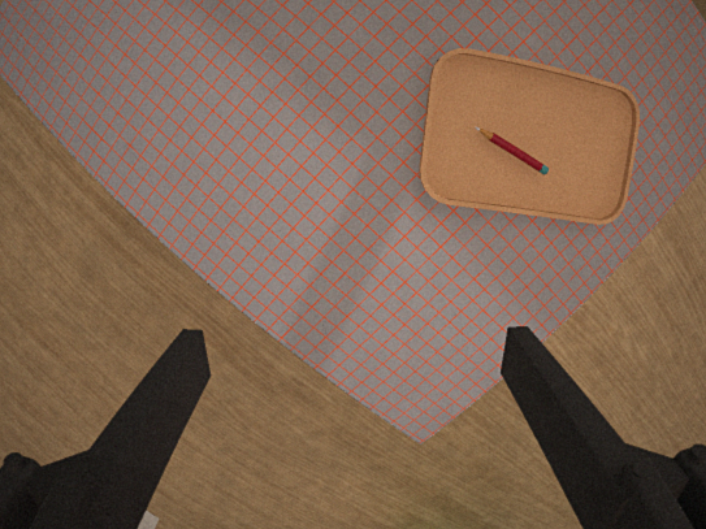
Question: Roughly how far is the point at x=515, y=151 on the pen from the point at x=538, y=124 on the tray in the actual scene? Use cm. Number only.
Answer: 4.1

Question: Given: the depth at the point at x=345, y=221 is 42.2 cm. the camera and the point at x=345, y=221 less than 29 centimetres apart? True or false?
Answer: False.

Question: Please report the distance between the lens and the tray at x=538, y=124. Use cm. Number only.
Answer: 38.2

